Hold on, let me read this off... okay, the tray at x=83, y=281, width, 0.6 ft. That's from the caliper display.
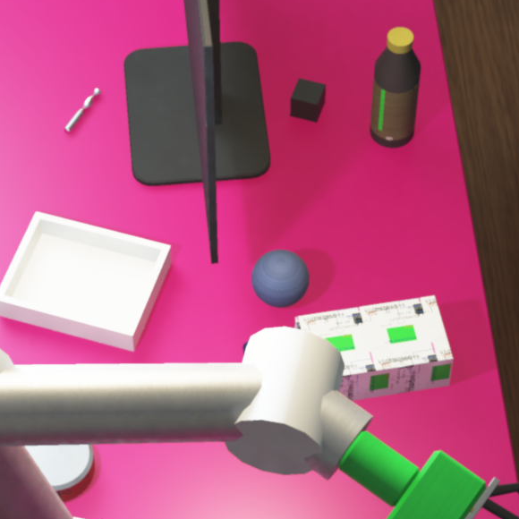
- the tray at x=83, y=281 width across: 0.6 ft
